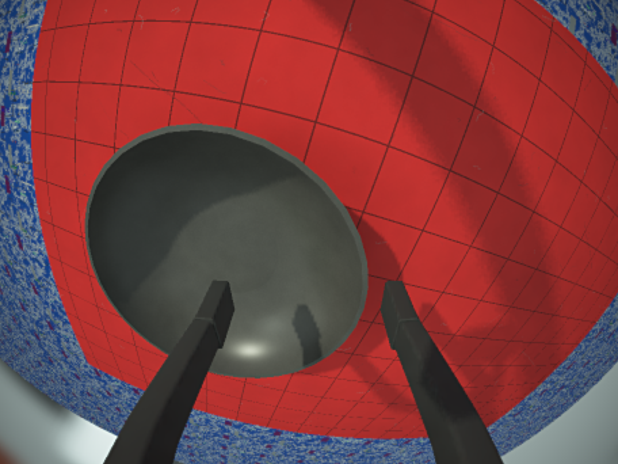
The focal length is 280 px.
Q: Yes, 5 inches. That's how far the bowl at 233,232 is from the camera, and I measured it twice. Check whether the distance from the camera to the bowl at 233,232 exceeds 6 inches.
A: no
